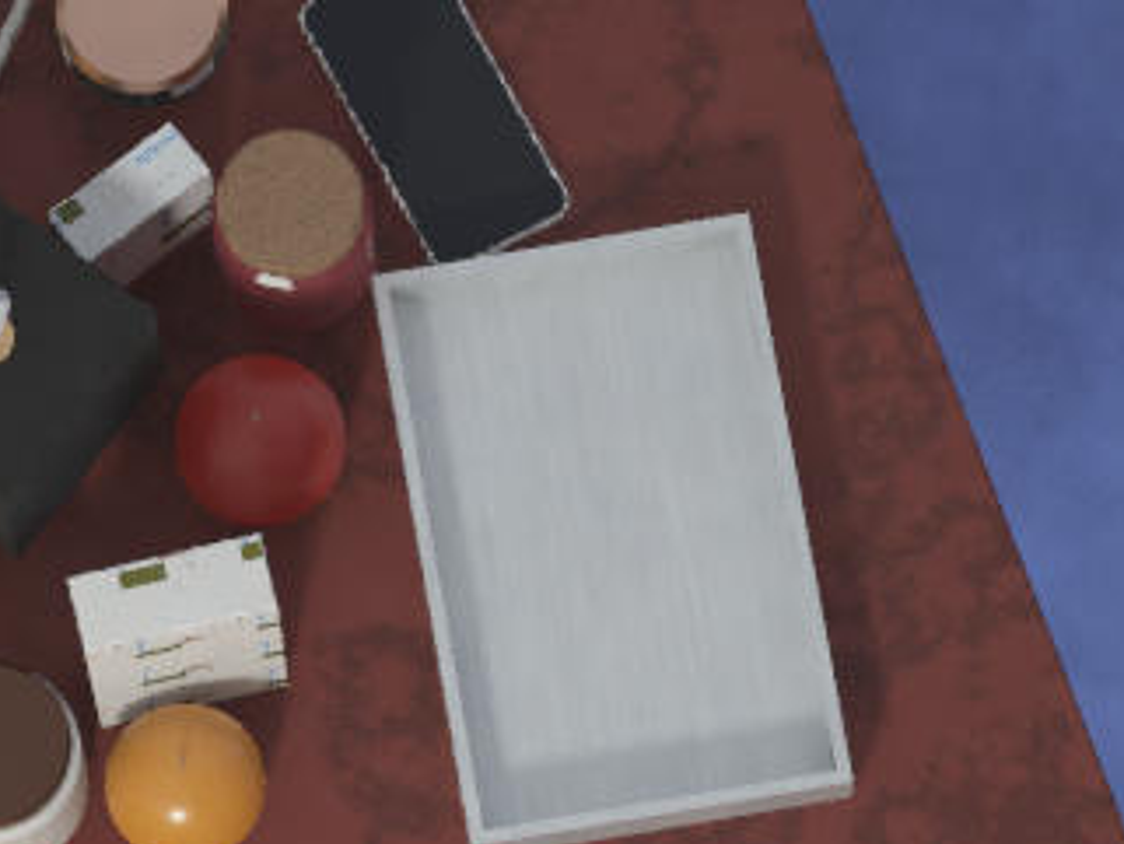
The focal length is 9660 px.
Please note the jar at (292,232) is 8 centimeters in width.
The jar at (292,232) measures 8 centimeters across.
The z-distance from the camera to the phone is 503 centimeters.
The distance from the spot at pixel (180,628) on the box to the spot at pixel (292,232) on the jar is 23 centimeters.
